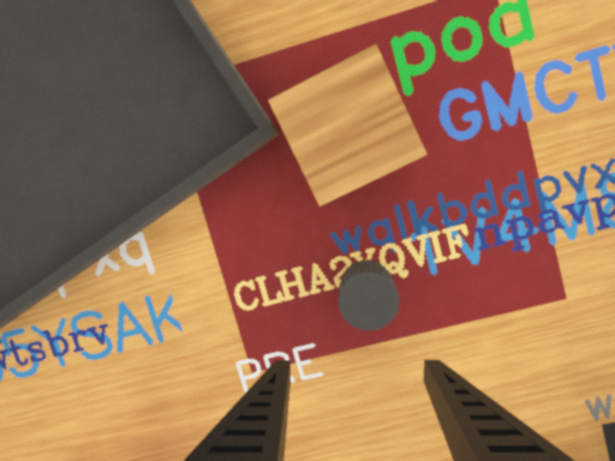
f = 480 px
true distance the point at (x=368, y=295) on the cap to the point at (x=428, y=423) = 7.2 cm
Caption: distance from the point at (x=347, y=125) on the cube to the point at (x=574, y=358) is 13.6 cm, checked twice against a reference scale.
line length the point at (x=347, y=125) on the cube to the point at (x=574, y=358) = 13.6 cm
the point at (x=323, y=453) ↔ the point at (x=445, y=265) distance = 9.8 cm
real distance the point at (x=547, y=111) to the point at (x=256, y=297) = 13.8 cm
